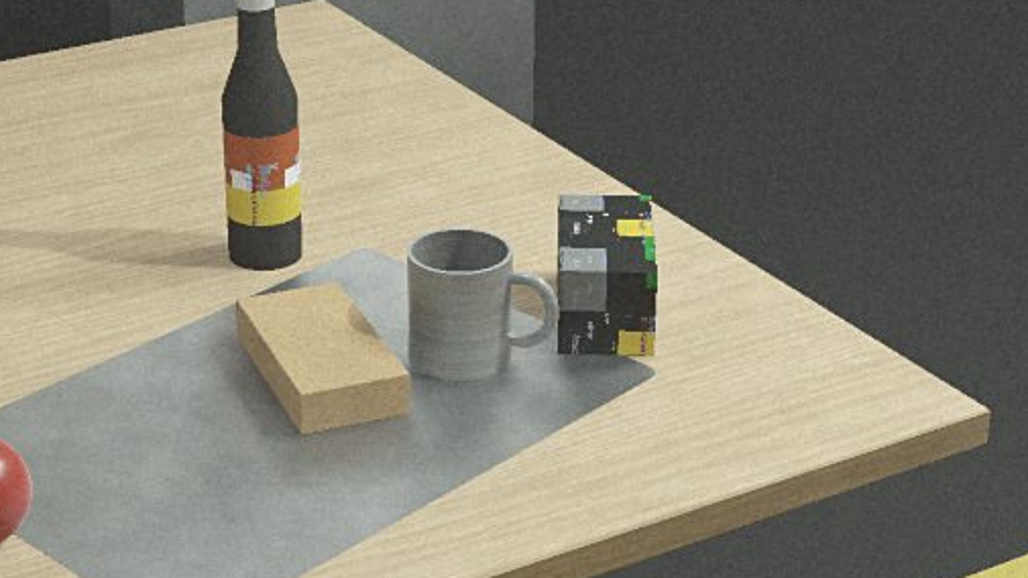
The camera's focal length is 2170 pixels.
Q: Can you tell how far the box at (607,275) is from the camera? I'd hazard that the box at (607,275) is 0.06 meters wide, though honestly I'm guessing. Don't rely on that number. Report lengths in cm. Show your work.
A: True span ≈ 7.0 cm
Edge pixels: (558, 275), (656, 275)
Span in pixels = 656 − 558 = 98 px
Distance from the camera = focal length × true span / span in pixels = 2170 × 7.0 / 98 = 155.0 cm
